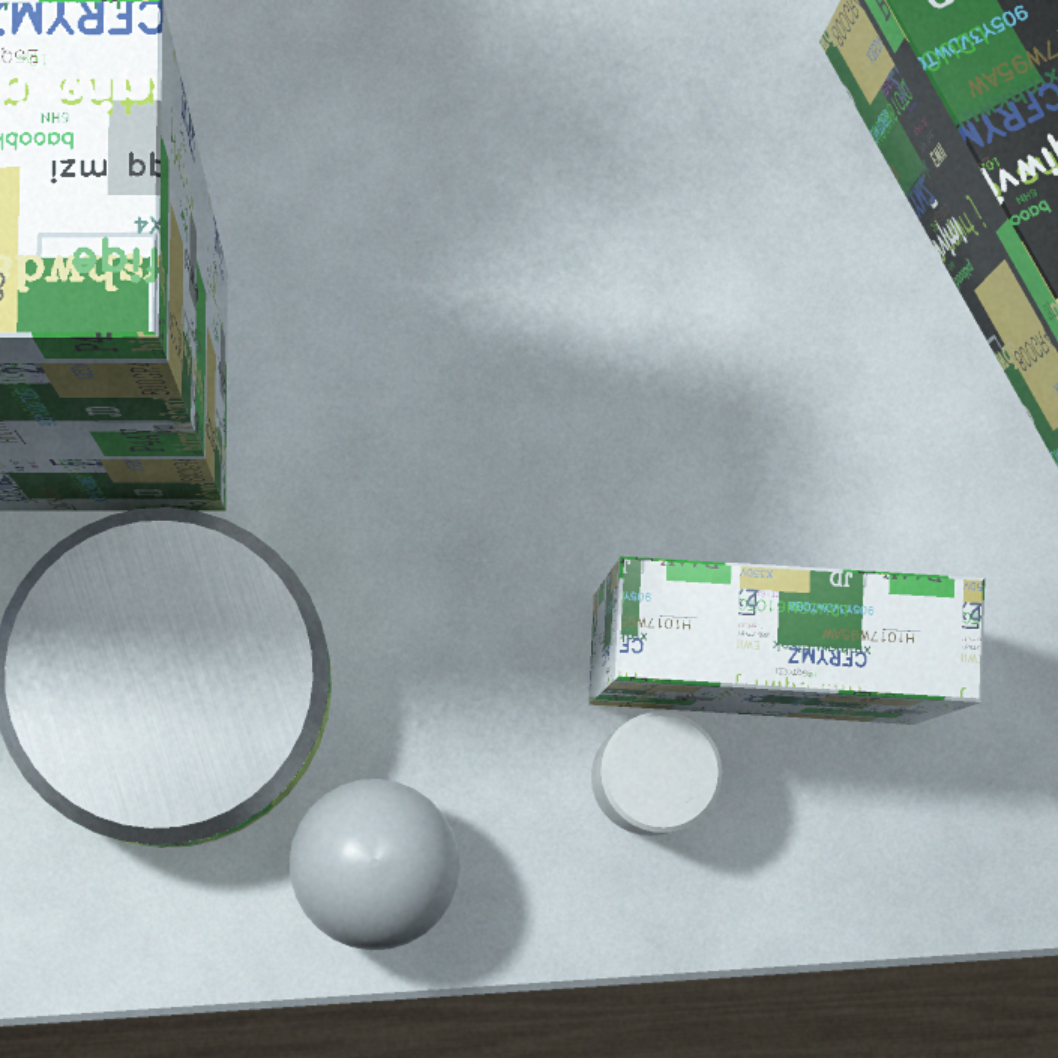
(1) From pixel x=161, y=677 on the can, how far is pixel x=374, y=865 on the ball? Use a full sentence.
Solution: The 3D distance between pixel x=161, y=677 on the can and pixel x=374, y=865 on the ball comes to 7.1 cm.
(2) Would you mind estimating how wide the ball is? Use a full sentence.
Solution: Width-wise, the ball comes in at 4.1 cm.
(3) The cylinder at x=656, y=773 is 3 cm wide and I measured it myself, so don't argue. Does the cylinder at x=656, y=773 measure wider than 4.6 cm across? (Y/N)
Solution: N
